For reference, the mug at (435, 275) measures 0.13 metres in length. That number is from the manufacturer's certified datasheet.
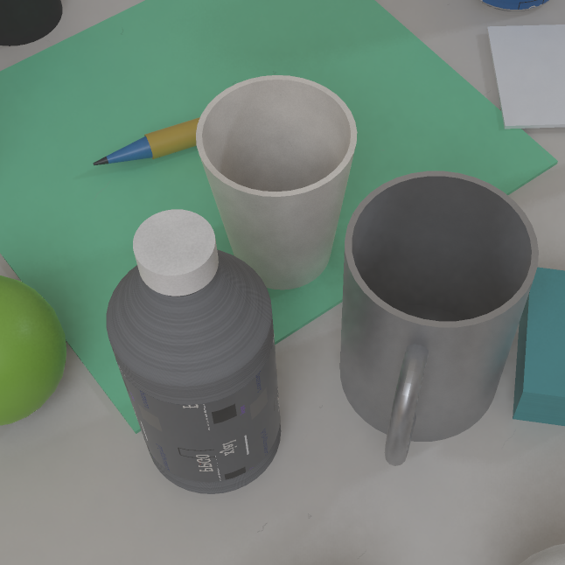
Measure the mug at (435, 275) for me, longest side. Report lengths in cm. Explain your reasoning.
Real size ≈ 13.0 cm (given)
So the length is 13.0 cm.
